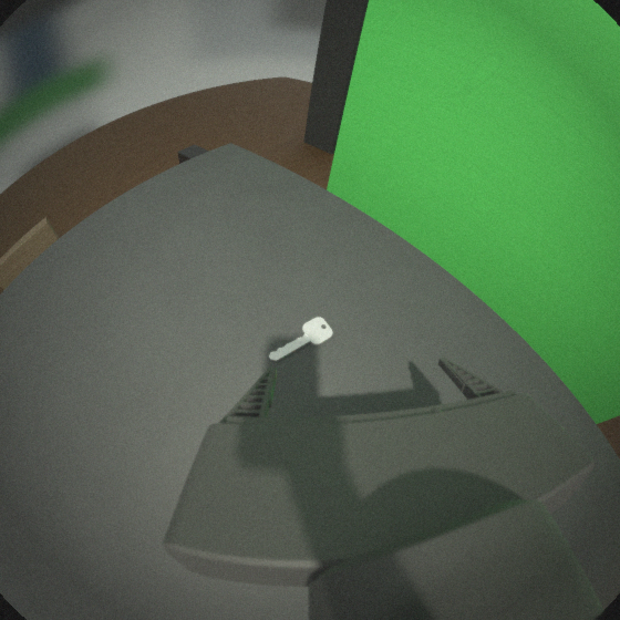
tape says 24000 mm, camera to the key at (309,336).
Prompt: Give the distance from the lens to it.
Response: It looks closer to 195 mm, so I'd double-check that 24000 mm.

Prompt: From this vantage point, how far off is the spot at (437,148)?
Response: Roughly 433 mm

